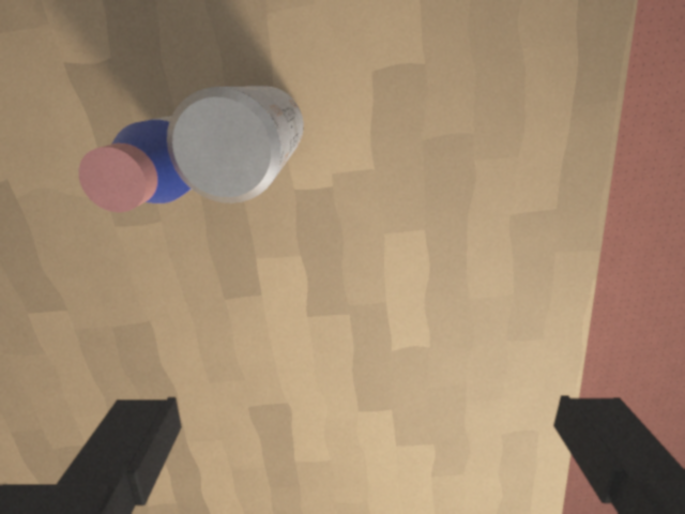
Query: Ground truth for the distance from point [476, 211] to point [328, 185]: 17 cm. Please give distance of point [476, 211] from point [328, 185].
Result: 17 cm
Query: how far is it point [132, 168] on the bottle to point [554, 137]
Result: 40.3 cm
